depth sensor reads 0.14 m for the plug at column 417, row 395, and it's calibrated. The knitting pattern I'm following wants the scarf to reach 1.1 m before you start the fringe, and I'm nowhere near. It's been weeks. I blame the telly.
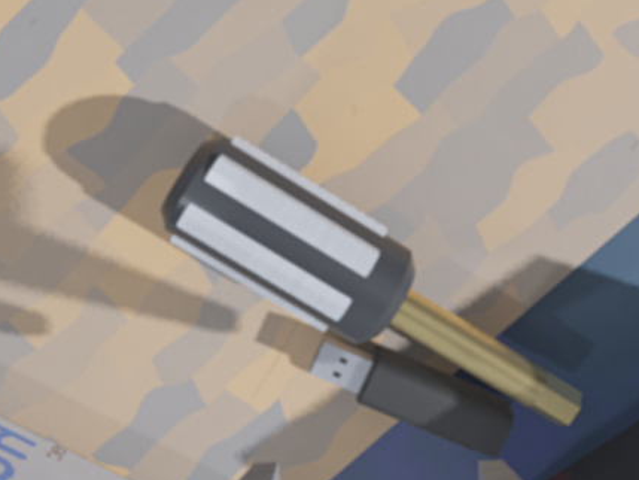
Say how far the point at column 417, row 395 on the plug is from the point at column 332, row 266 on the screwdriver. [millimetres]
28 mm
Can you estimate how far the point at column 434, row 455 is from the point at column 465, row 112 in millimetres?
61 mm
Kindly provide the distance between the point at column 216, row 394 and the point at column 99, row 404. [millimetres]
20 mm
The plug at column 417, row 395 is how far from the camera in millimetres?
140 mm
